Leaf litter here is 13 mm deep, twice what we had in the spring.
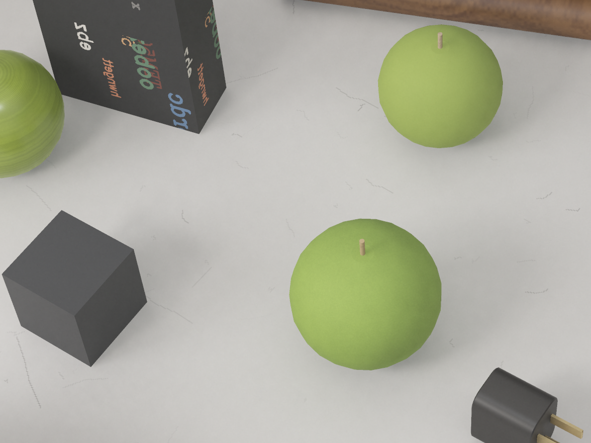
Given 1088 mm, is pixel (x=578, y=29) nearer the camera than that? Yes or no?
yes
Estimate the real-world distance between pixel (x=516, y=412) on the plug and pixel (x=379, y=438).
76 mm
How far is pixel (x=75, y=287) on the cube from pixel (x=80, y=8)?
163 mm
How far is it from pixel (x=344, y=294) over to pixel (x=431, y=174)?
145 mm
